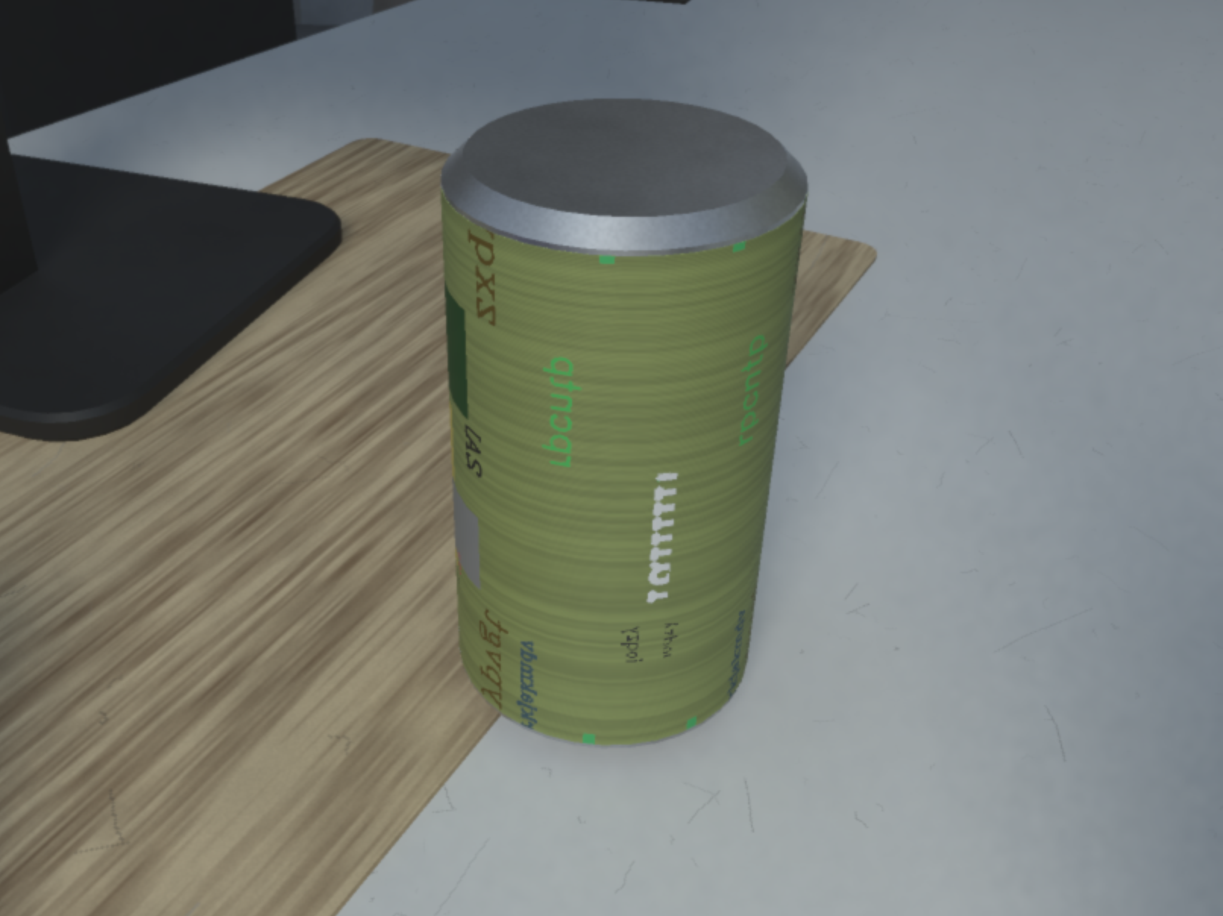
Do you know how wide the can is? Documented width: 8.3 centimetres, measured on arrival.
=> 8.3 centimetres.
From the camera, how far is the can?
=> 29.4 centimetres.
